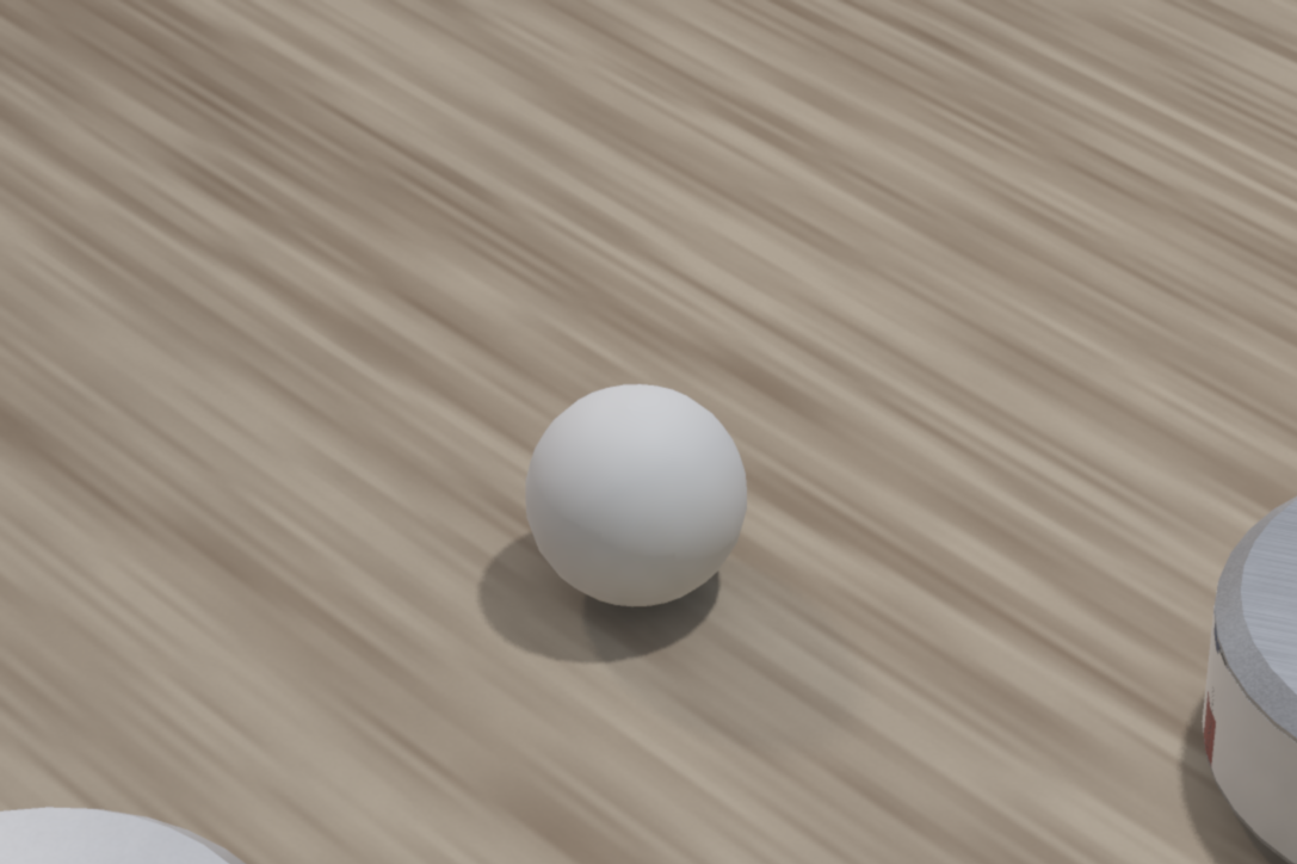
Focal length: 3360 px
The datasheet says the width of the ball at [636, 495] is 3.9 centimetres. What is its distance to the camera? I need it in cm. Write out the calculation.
Actual size = 3.9 cm, as given
Edge pixels: (525, 495), (746, 495)
Size in pixels = 746 − 525 = 221 px
Depth = focal length × actual size / size in pixels = 3360 × 3.9 / 221 = 59.3 cm
